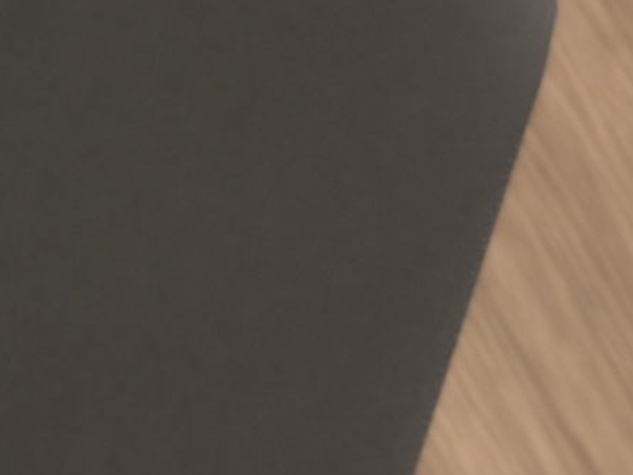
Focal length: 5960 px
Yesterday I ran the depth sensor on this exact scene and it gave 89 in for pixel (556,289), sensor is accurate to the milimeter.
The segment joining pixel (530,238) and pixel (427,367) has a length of 65 in.
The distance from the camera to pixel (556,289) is 89 in.
